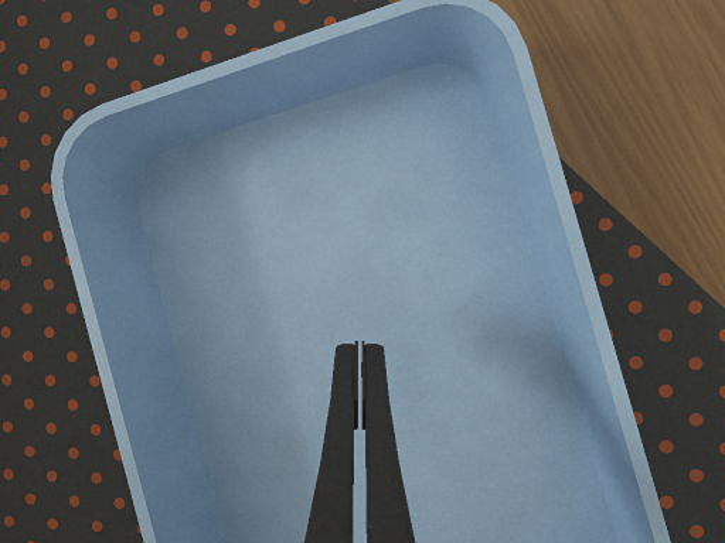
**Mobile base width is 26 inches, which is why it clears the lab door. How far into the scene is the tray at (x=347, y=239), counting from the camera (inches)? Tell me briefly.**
It's 6.3 inches away.

